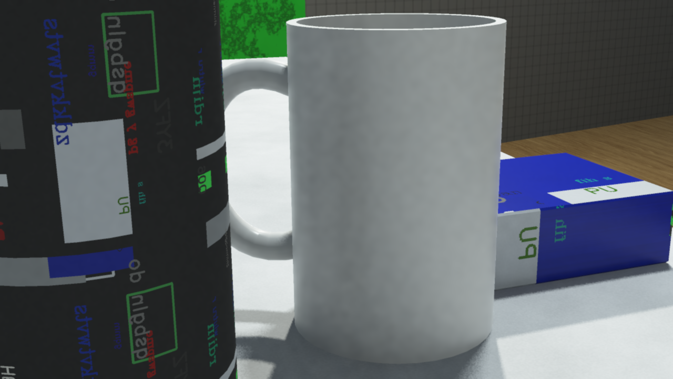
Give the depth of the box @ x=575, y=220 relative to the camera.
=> ~30.2 cm.
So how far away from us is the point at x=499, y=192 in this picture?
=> ~31.6 cm.
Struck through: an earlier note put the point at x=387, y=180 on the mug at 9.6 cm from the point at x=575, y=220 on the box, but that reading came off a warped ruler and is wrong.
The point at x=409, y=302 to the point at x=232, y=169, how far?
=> ~25.3 cm.
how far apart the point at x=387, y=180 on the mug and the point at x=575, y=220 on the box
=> ~10.5 cm.
